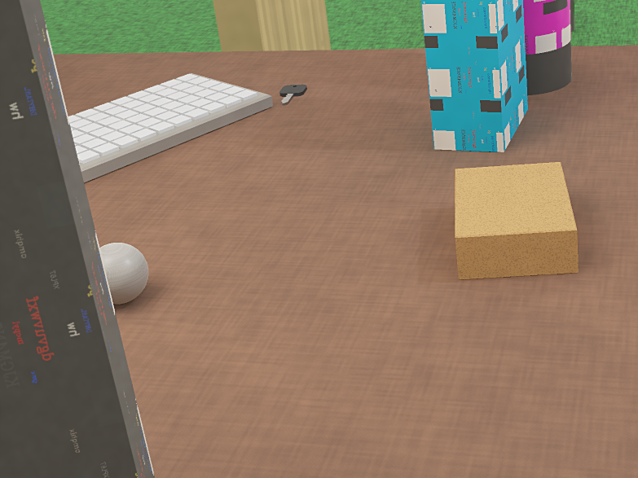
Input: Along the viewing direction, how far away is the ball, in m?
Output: 0.653m.
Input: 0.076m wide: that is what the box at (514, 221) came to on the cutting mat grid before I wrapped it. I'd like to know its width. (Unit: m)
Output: 0.076m.
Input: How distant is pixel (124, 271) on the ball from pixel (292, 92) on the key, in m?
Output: 0.392m.
